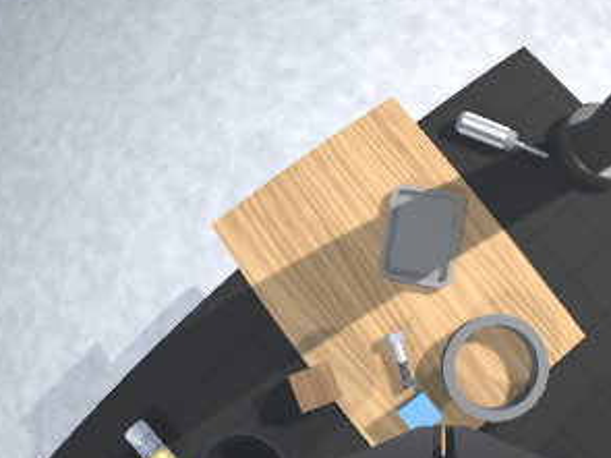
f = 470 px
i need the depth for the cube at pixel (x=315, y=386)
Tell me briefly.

About 38.2 centimetres from the camera.

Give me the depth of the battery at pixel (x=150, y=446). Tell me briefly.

40.8 centimetres.

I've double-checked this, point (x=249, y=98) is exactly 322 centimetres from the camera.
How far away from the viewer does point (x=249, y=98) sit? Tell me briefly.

322 centimetres.

